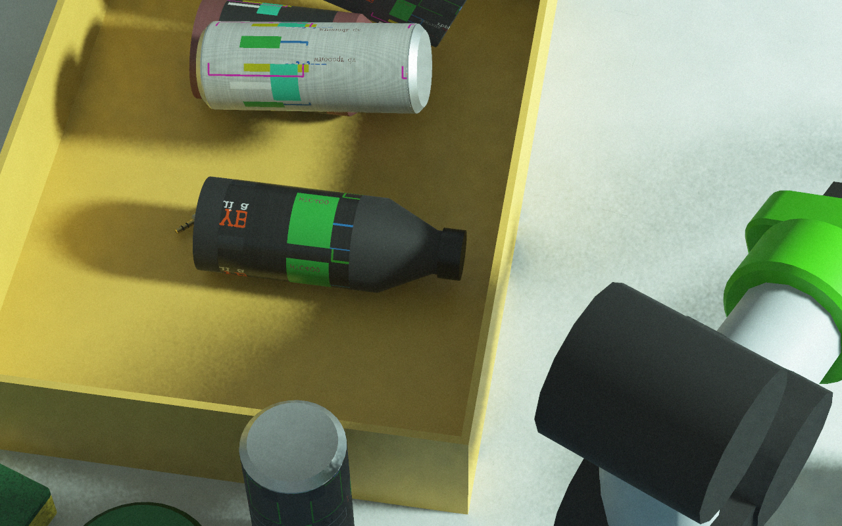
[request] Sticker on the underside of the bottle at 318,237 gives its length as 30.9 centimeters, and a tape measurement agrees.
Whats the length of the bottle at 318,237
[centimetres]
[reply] 30.9 centimeters
